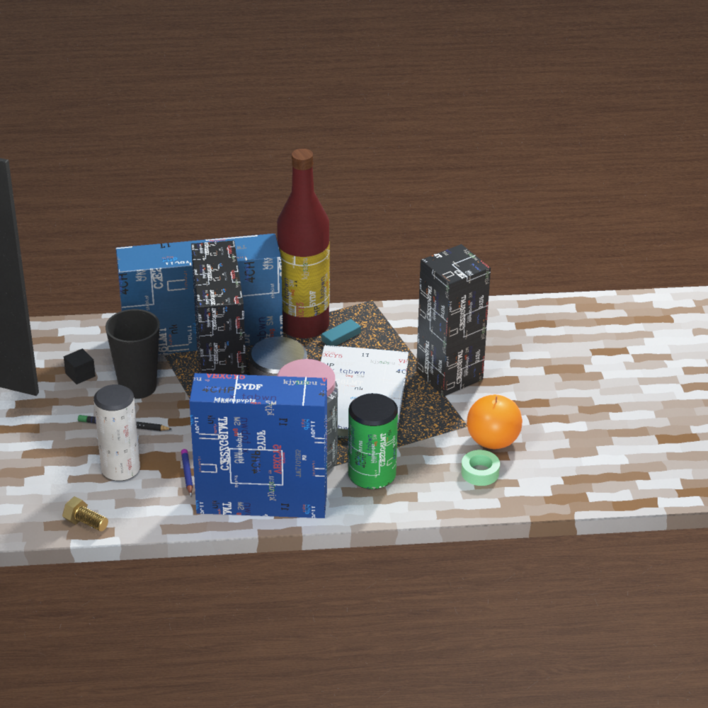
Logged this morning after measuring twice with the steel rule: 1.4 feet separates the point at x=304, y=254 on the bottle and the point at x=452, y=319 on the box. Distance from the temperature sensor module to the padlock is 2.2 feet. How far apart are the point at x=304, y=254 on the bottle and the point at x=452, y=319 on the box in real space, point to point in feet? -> 1.4 feet.
